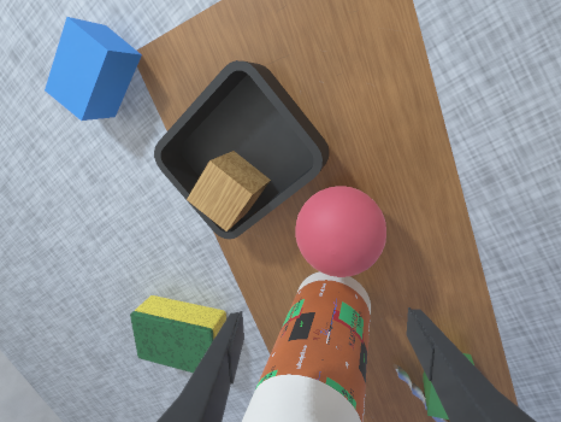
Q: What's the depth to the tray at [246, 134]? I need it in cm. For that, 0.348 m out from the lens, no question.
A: No need to estimate: it's 34.8 centimetres.
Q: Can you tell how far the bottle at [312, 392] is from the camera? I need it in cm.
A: That's 23.5 centimetres.
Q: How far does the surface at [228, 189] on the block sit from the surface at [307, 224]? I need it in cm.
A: I get 9 centimetres.
